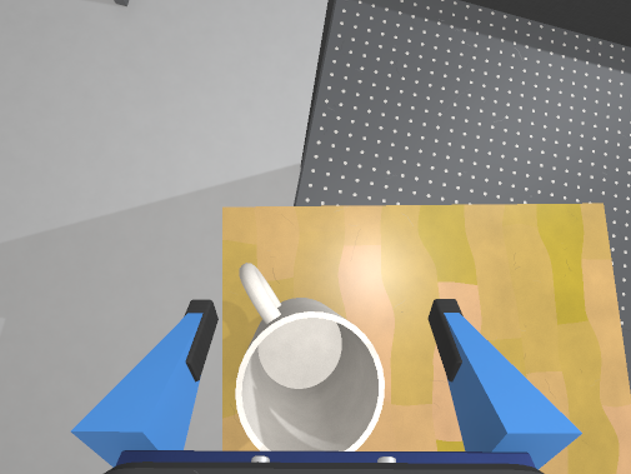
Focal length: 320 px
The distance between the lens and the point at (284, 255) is 10.3 in.
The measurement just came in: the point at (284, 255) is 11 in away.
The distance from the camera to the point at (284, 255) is 11 in.
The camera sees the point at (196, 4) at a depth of 50 in.
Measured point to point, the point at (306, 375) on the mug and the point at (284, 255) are 4.1 in apart.
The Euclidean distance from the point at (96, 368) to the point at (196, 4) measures 55.7 in.
